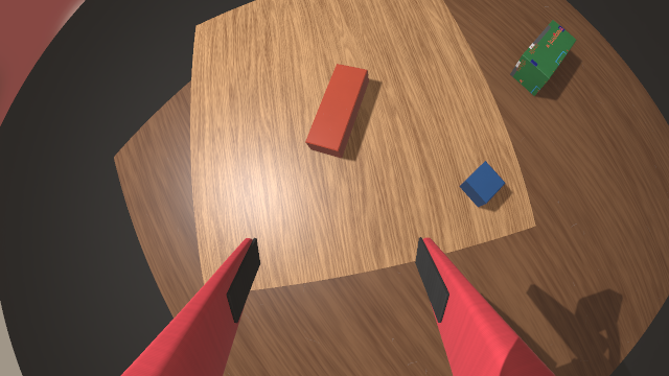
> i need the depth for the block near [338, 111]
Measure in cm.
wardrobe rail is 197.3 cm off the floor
about 33.2 cm
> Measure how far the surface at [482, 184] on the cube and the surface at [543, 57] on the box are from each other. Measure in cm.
about 19.9 cm
